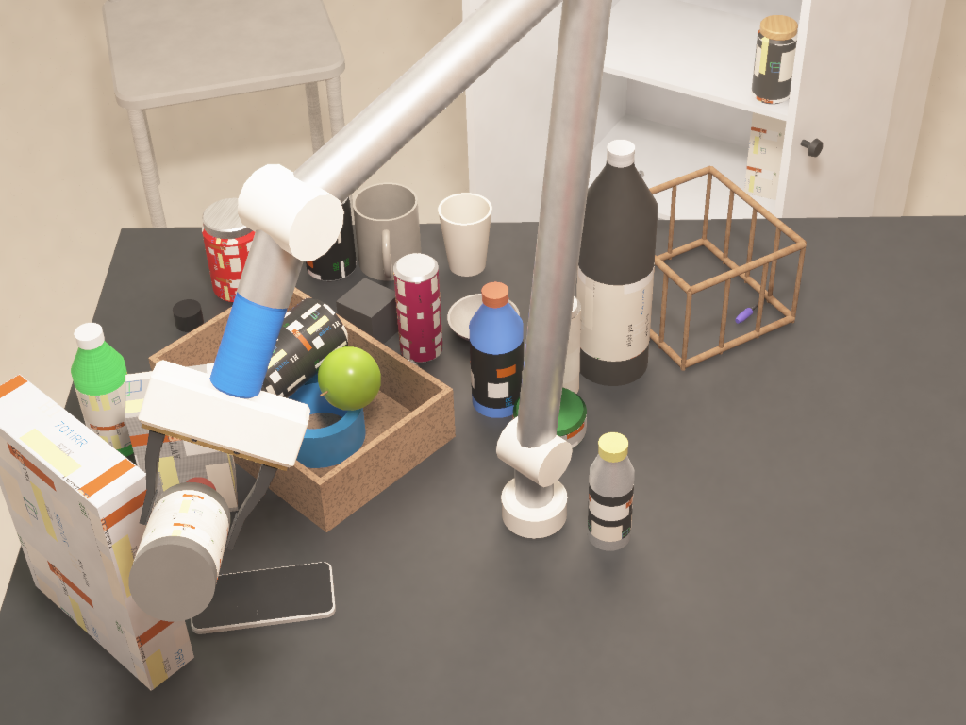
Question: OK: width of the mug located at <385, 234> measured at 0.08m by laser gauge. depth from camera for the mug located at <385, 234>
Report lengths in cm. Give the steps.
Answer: Actual size = 8.0 cm (from the question)
Edge pixels: (356, 234), (419, 229)
Apparent size = √((419 − 356)² + (234 − 229)²) = 63 px
Focal length ≈ 1480 px
Depth = focal length × actual size ÷ apparent size = 1480 × 8.0 ÷ 63 = 187.9 cm
